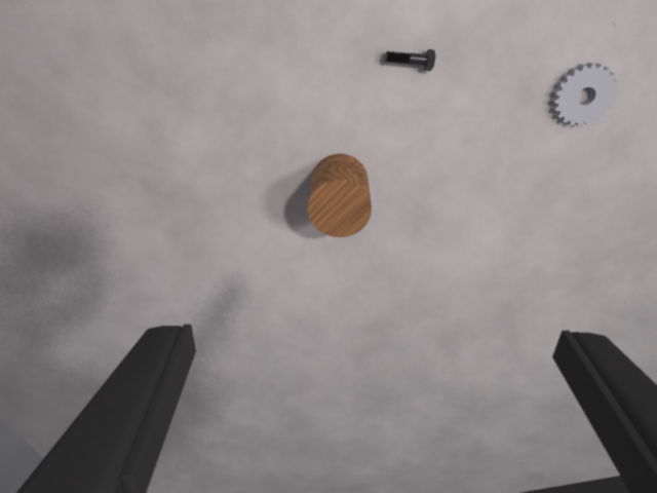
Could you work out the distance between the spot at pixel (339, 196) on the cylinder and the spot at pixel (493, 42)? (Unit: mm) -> 153 millimetres
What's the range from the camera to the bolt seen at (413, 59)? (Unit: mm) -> 323 millimetres
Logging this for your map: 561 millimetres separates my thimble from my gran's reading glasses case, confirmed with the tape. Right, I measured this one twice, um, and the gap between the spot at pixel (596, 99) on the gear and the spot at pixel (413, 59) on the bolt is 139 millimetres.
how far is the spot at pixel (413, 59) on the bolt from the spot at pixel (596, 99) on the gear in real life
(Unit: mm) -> 139 millimetres
